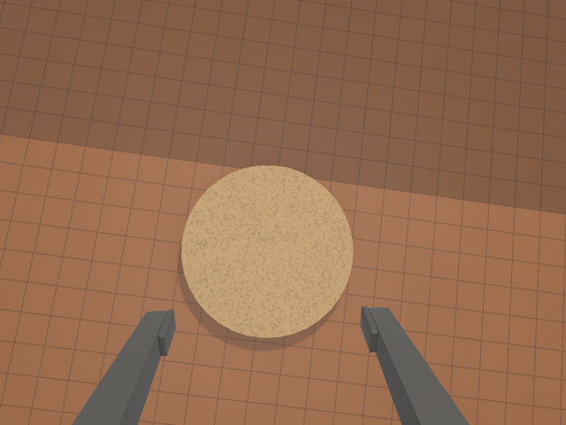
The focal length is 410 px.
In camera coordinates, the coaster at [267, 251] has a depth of 216 millimetres.
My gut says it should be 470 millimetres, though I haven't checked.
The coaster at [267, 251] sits 216 millimetres from the camera.
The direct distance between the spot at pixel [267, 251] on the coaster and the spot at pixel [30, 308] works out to 124 millimetres.
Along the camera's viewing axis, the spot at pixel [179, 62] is 231 millimetres out.
